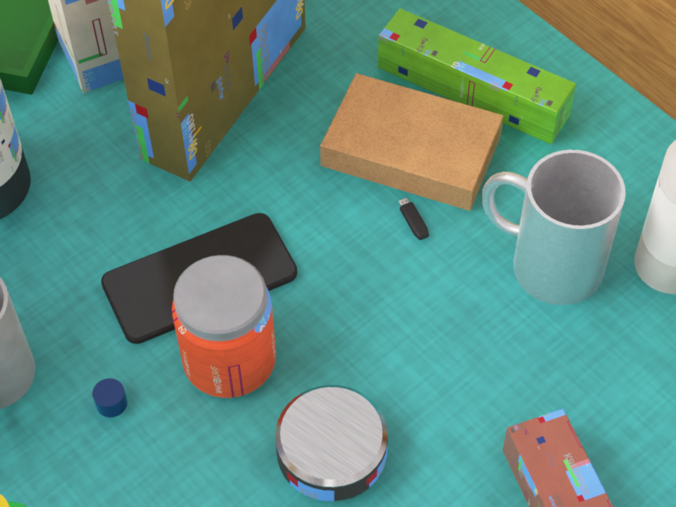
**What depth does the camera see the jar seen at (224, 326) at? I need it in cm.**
102.5

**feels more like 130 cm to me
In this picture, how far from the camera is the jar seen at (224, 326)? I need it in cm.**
102.5

